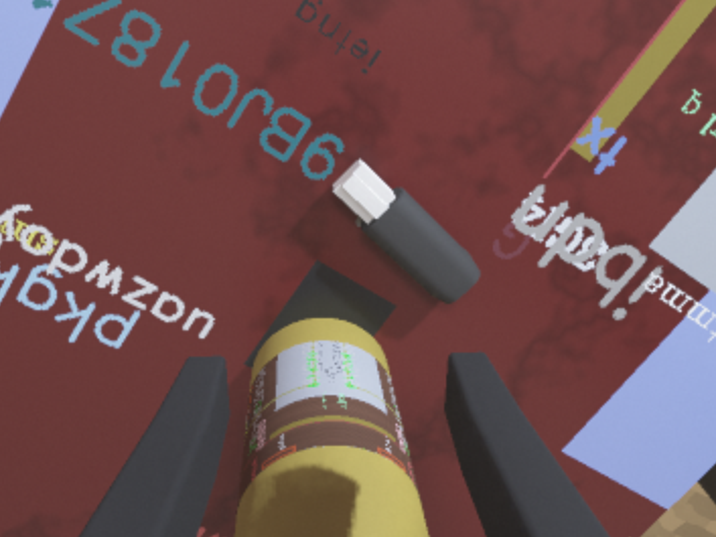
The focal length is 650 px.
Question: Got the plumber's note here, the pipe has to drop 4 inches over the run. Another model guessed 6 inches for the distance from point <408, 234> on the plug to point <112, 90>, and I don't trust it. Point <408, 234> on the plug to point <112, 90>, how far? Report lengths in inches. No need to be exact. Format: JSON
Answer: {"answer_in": 4}

